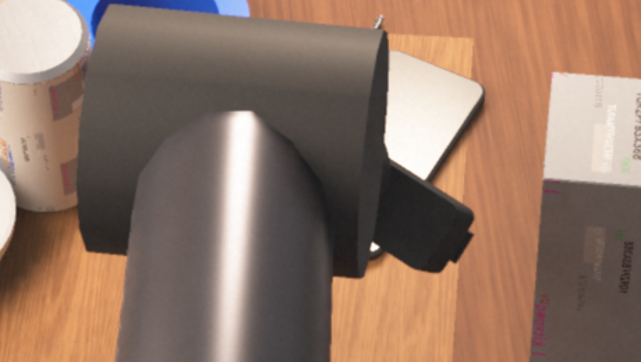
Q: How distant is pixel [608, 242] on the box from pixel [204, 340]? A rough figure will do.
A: The distance is about 41 cm.
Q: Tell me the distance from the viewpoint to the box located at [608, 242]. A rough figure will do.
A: Roughly 135 cm from the viewpoint.
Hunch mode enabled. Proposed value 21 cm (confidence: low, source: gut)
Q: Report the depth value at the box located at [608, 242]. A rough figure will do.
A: The box located at [608, 242] sits about 135 cm away.
